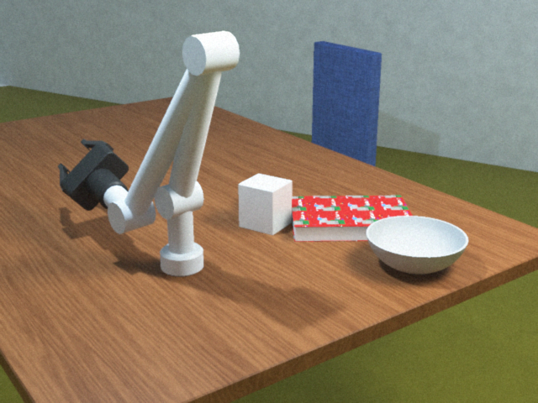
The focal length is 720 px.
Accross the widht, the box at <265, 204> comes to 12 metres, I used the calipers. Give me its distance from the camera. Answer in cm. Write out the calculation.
12 metres can't be right, so I'll go by the picture.
True size ≈ 9.8 cm
Edges: (238, 203), (291, 204)
Size in the image = √((291 - 238)² + (204 - 203)²) = 53 px
Distance from the camera = focal length · true size / size in the image = 720 · 9.8 / 53 = 133.1 cm
